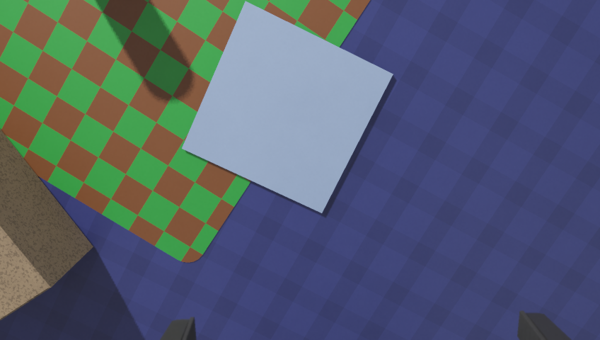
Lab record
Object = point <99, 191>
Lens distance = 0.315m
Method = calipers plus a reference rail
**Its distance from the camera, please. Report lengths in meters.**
0.315

